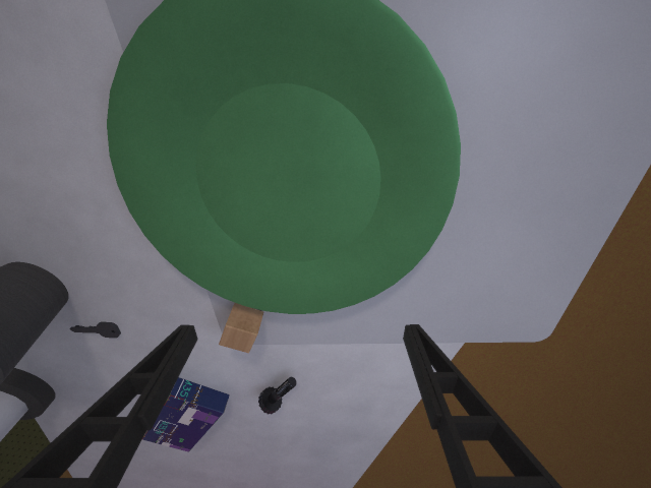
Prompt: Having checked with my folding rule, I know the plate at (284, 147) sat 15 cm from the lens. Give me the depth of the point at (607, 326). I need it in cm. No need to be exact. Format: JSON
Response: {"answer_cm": 107}

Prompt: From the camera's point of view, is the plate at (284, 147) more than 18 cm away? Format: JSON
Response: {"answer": false}

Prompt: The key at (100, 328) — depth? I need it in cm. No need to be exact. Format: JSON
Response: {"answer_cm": 23}

